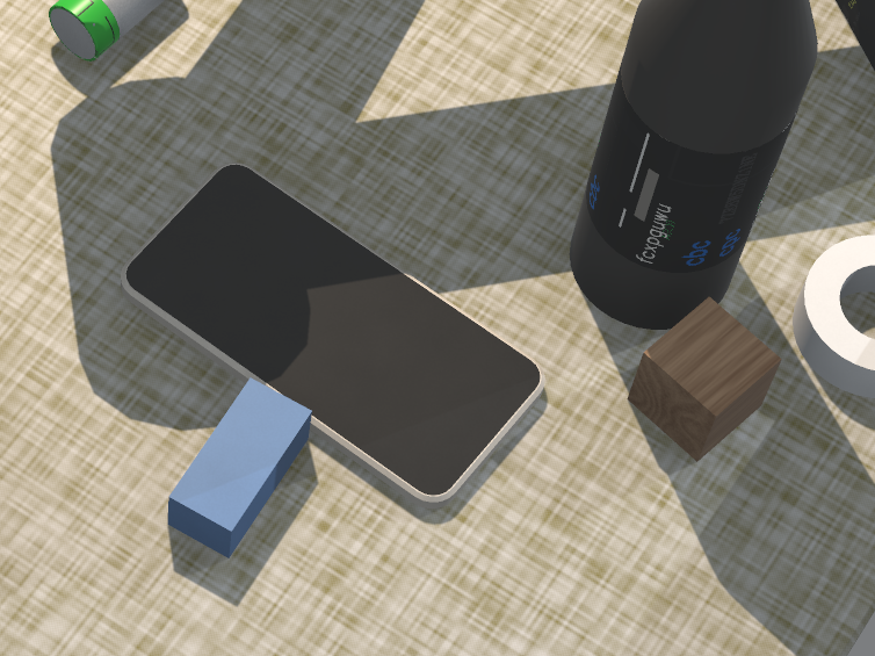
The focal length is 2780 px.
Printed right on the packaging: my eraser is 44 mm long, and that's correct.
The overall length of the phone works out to 148 mm.
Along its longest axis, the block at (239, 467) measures 59 mm.
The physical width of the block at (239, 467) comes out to 28 mm.
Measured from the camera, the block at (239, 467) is 958 mm away.
